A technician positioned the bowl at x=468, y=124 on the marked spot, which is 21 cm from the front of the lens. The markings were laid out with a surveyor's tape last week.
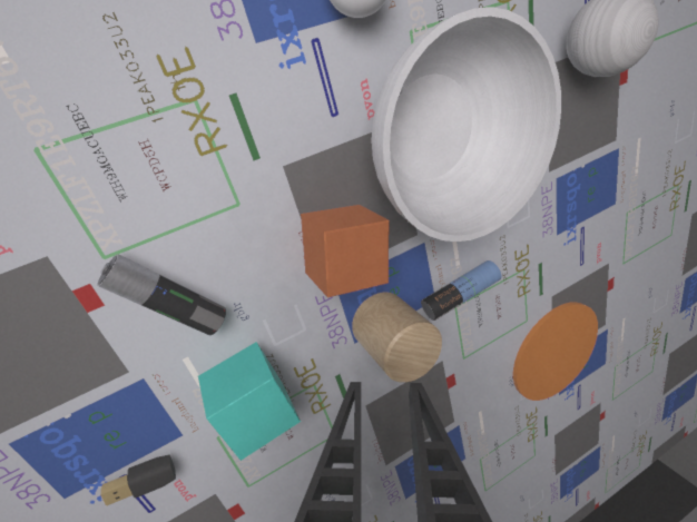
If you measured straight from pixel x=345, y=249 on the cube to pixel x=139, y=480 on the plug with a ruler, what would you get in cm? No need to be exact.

Straight line: 15 cm.

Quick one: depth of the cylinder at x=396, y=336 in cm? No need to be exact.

The depth is 20 cm.

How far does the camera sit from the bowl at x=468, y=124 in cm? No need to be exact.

Using the given value, 21 cm.

